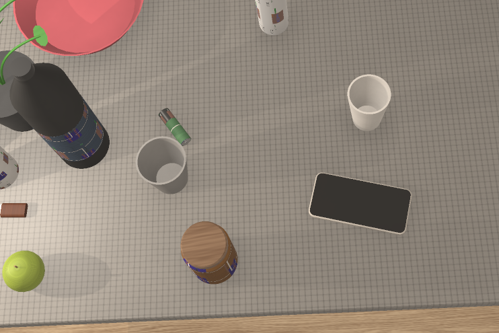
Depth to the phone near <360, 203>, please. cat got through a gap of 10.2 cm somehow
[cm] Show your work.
Real size ≈ 7.6 cm
Edges: (356, 225), (365, 180)
Size in pixels = √((365 − 356)² + (225 − 180)²) = 46 px
Focal length ≈ 810 px
Depth = focal length × real size ÷ size in pixels = 810 × 7.6 ÷ 46 = 133.8 cm
